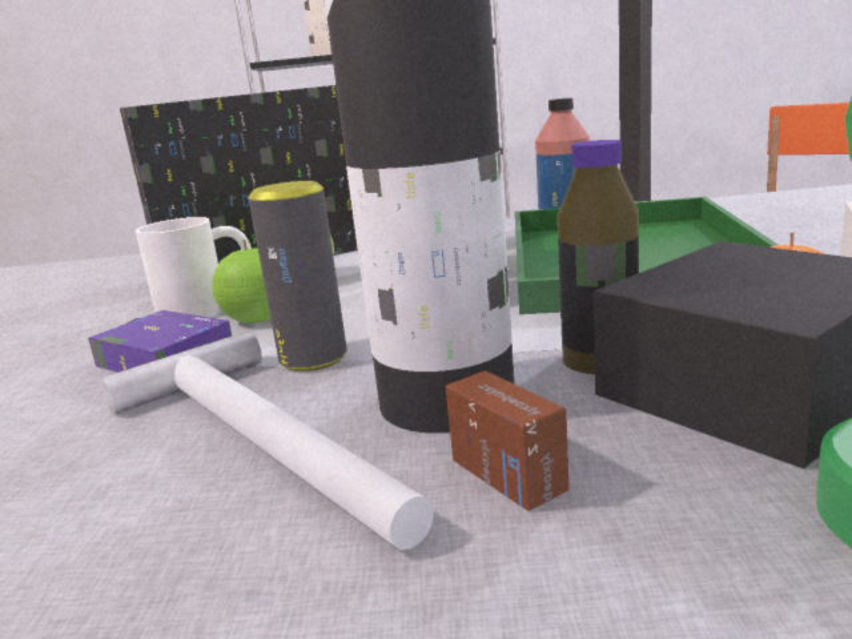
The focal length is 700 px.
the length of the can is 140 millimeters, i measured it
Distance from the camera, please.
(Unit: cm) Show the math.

Real size = 14.0 cm (from the question)
Endpoints: (284, 182), (312, 371)
Apparent size = √((312 − 284)² + (371 − 182)²) = 191 px
Depth = focal length × real size ÷ apparent size = 700 × 14.0 ÷ 191 = 51.3 cm
